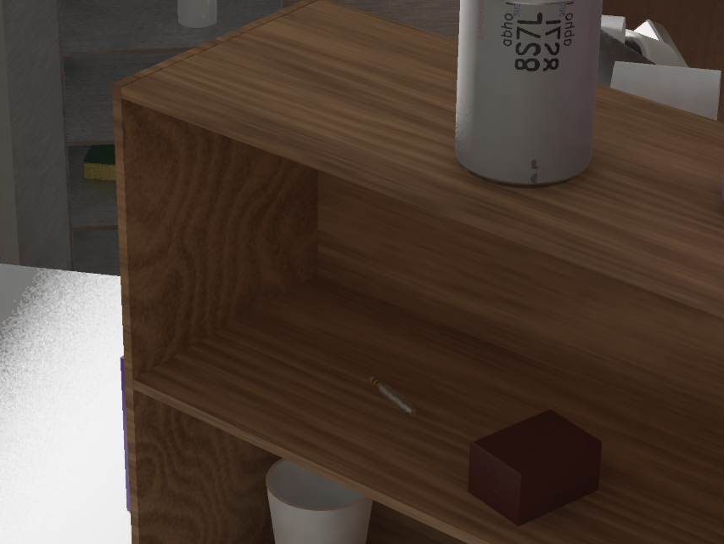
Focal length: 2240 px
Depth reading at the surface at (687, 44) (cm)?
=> Relative to the camera, the surface at (687, 44) sits at a depth of 496.2 cm.
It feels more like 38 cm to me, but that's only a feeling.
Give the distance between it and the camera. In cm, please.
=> In camera coordinates, the surface at (687, 44) has a depth of 496.2 cm.
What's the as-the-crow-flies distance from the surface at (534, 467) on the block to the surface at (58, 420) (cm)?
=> As the crow flies, the surface at (534, 467) on the block to the surface at (58, 420) is 93.2 cm.
